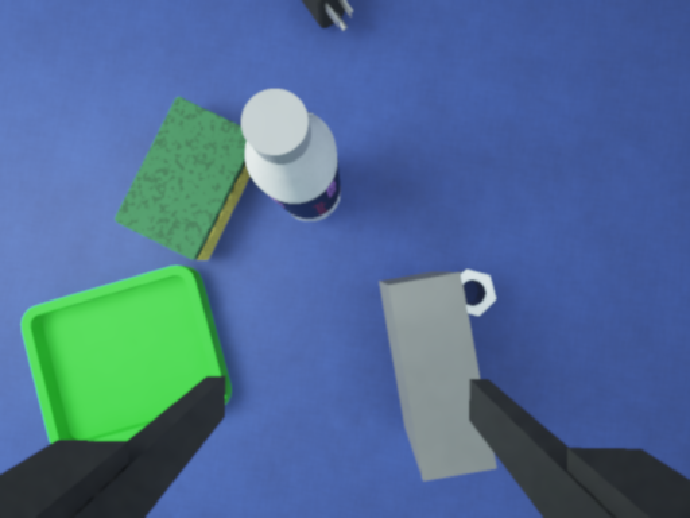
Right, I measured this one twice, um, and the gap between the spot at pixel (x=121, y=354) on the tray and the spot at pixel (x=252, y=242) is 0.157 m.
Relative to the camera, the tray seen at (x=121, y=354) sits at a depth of 0.296 m.
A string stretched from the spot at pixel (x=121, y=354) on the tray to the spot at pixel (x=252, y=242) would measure 0.157 m.
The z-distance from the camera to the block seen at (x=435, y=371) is 0.22 m.
